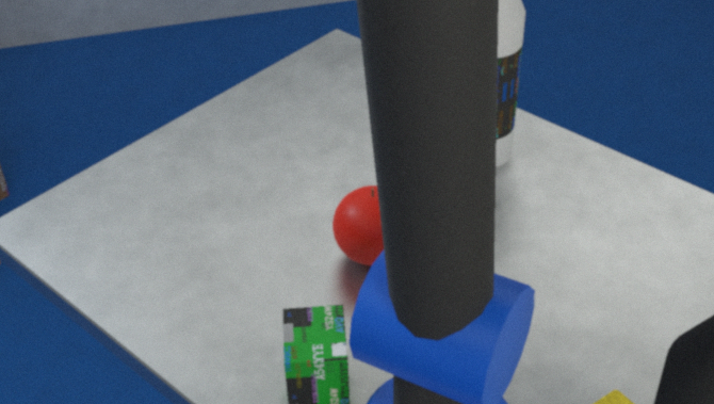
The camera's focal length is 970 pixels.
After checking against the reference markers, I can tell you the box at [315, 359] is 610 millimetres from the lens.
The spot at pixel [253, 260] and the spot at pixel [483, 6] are 429 millimetres apart.
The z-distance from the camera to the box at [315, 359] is 610 millimetres.
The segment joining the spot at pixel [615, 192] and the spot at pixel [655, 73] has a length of 1465 millimetres.
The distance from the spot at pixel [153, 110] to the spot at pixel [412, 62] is 1801 millimetres.
